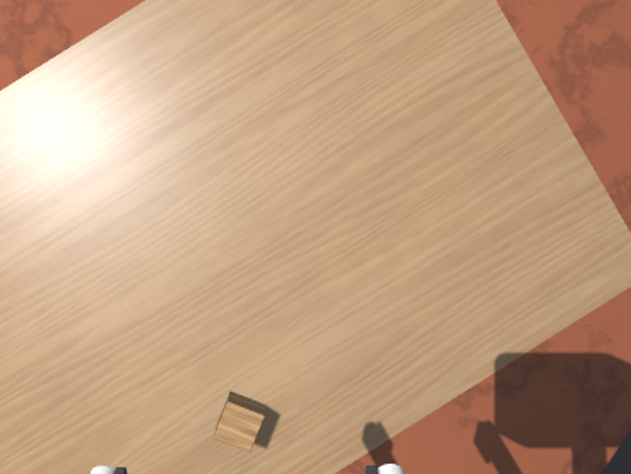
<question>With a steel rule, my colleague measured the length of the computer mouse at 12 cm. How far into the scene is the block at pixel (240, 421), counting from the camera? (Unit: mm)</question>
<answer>276 mm</answer>
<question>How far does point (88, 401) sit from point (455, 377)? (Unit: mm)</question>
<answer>207 mm</answer>
